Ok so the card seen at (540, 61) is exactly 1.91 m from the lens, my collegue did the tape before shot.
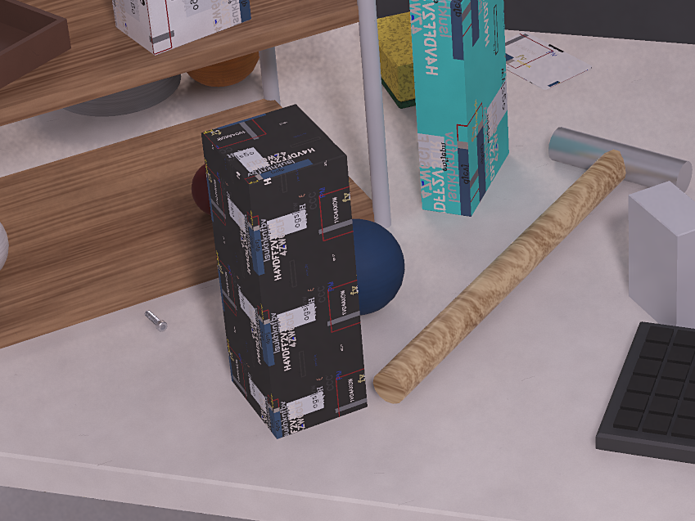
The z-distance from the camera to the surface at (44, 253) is 1.7 m.
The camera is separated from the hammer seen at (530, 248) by 1.64 m.
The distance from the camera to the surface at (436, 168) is 1.71 m.
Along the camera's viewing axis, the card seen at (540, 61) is 1.91 m out.
